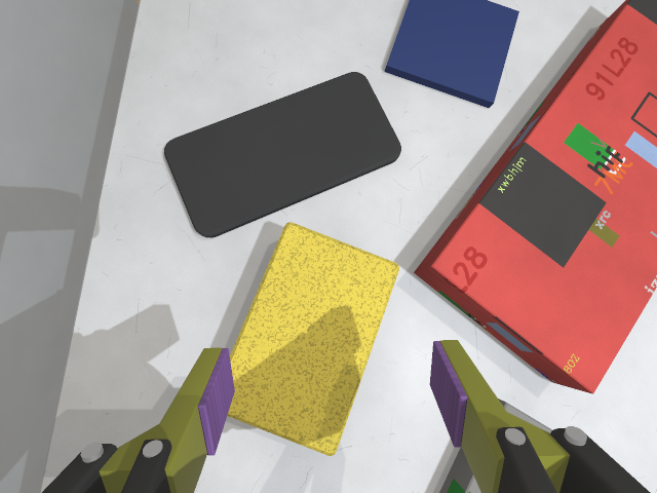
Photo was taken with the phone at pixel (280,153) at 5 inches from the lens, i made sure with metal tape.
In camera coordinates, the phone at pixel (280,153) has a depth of 5 inches.
